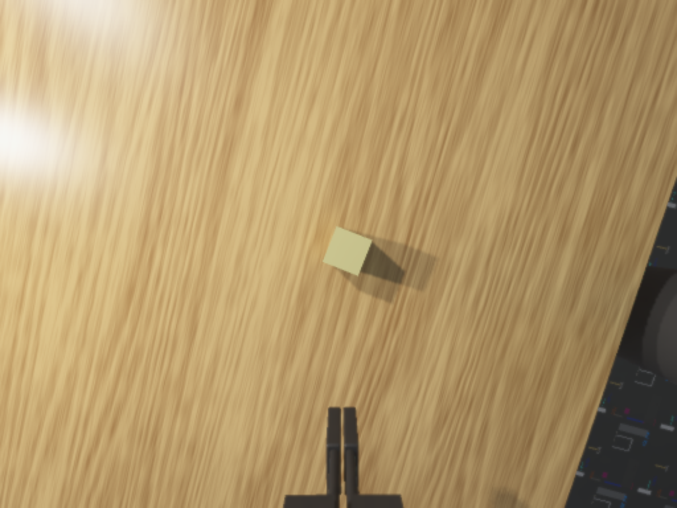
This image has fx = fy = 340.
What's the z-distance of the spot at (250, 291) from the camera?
About 24cm.
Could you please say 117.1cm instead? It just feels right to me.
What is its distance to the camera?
It's about 24cm away.
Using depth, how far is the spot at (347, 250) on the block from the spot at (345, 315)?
~5.3cm
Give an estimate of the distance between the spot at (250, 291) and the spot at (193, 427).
Estimated: 10.9cm.
